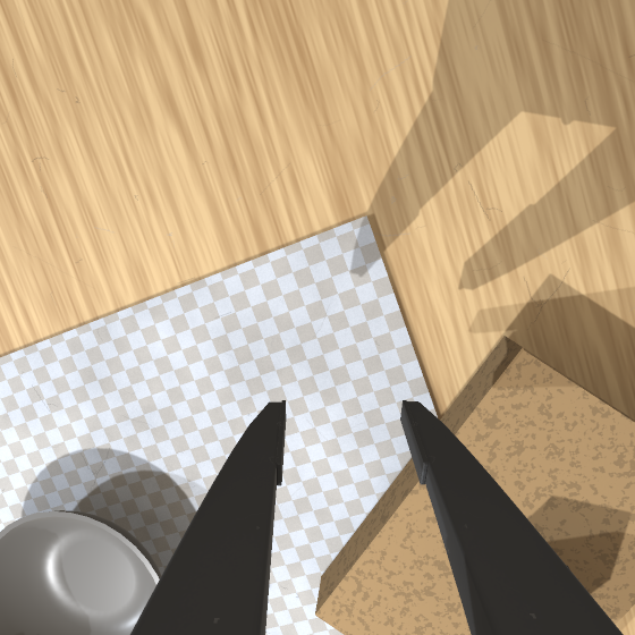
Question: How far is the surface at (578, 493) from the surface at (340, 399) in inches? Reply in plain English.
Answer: Straight-line distance, the surface at (578, 493) to the surface at (340, 399): 5 inches.

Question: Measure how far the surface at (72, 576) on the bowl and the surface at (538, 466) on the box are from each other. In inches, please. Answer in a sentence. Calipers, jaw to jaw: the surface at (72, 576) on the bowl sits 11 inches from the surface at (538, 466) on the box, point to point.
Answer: The 3D distance between the surface at (72, 576) on the bowl and the surface at (538, 466) on the box comes to 11 inches.

